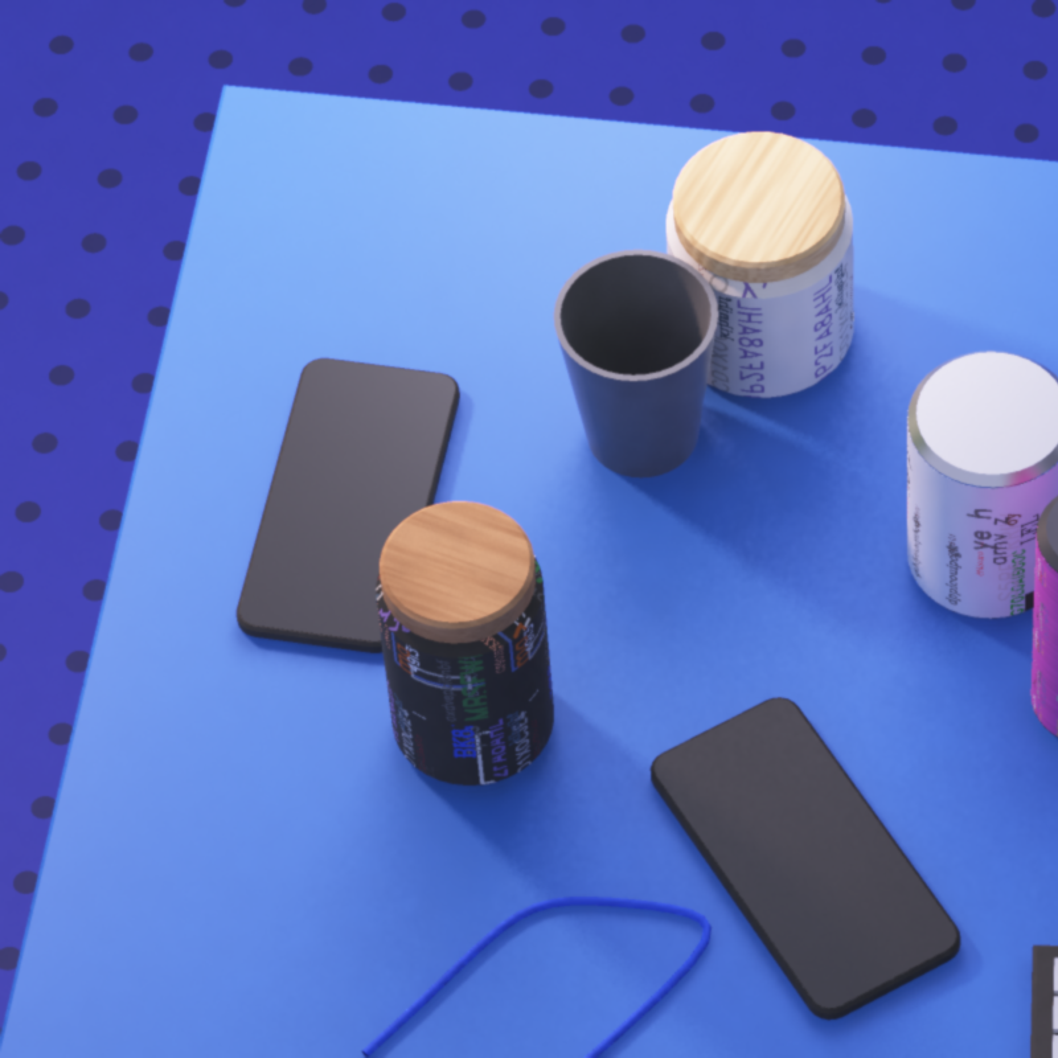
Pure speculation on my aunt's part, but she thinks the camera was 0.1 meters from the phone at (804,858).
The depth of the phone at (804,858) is 2.6 meters.
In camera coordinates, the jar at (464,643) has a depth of 2.6 meters.
